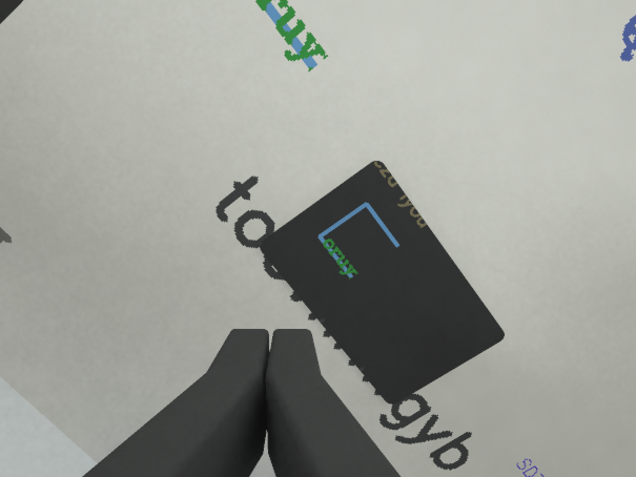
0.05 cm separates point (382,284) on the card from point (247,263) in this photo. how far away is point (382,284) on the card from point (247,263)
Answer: Roughly 0.05 m. The 0.05 cm figure must have the wrong number or unit.
